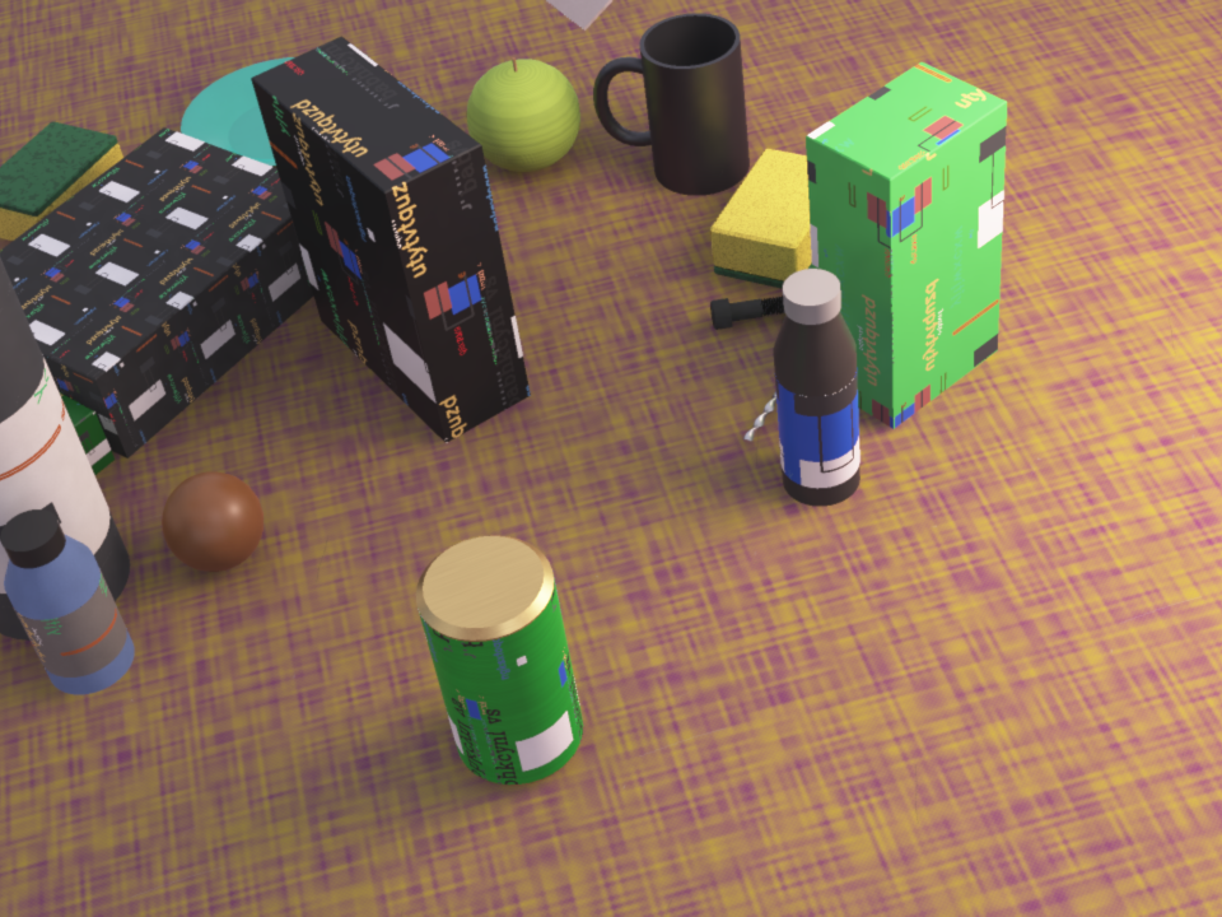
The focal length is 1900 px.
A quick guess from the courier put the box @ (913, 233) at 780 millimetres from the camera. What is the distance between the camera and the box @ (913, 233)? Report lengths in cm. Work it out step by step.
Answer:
Physical size ~ 20.4 cm
Opposite edges: (894, 427), (908, 71)
Apparent size = sqrt((908 - 894)**2 + (427 - 71)**2) = 356 px
Depth = focal length * physical size / apparent size = 1900 * 20.4 / 356 = 108.9 cm
